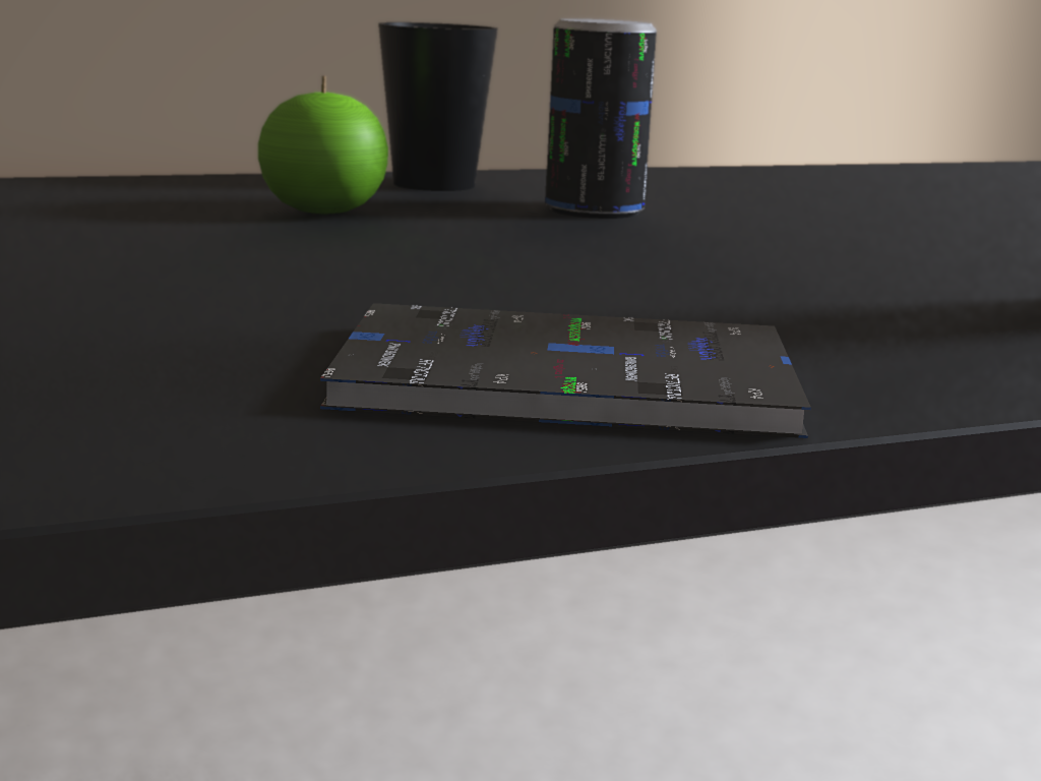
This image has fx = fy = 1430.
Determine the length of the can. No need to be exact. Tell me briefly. It comes to about 12 cm.
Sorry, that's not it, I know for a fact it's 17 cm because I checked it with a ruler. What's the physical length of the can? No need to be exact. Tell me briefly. 17 cm.
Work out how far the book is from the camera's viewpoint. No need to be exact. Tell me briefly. The camera is 74 cm from the book.
